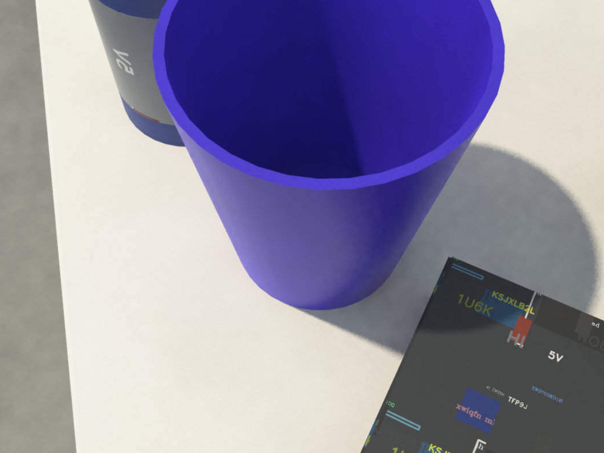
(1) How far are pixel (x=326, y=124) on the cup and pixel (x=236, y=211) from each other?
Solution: 8.6 centimetres
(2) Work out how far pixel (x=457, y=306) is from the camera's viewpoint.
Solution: 24.6 centimetres
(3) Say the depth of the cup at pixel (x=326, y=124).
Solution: 28.8 centimetres
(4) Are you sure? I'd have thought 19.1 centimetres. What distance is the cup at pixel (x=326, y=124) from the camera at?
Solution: 28.8 centimetres
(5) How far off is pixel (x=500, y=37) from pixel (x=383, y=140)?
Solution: 8.4 centimetres
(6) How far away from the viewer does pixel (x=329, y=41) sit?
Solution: 25.6 centimetres
